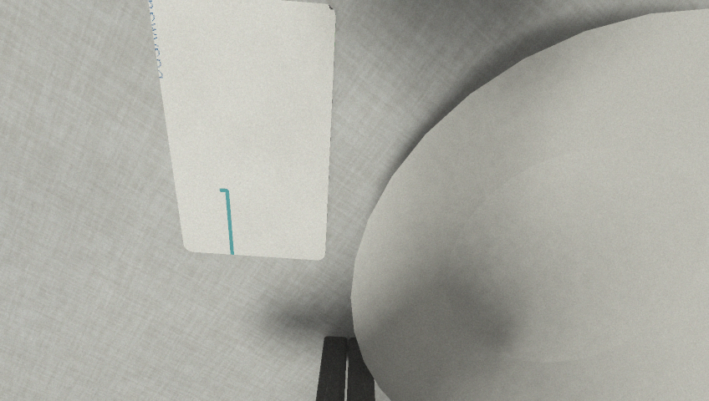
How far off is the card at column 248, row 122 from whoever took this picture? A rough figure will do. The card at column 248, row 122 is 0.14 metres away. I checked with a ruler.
0.14 metres
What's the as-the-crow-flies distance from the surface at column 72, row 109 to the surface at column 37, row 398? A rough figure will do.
roughly 0.2 metres
